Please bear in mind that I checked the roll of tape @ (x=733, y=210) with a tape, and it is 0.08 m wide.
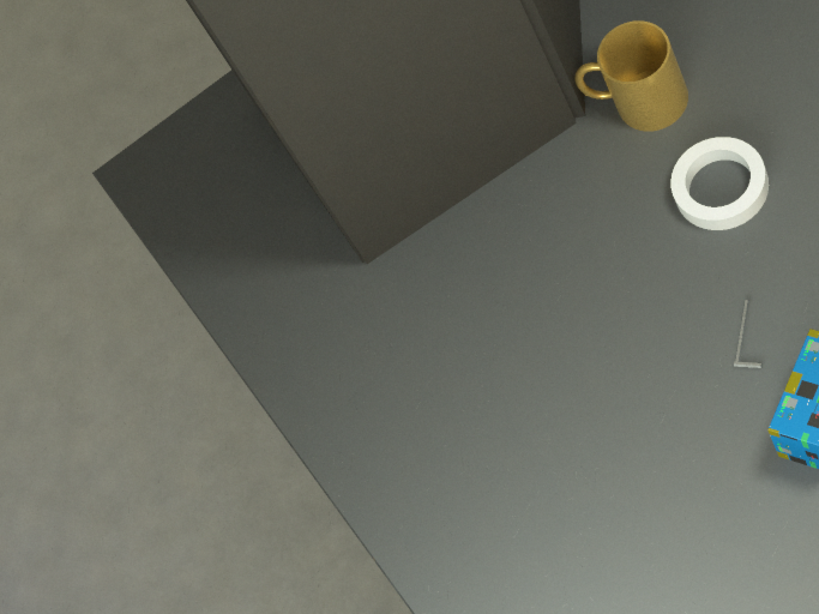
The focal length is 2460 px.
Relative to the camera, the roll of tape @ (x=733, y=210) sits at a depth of 2.07 m.
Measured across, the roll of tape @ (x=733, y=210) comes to 0.08 m.
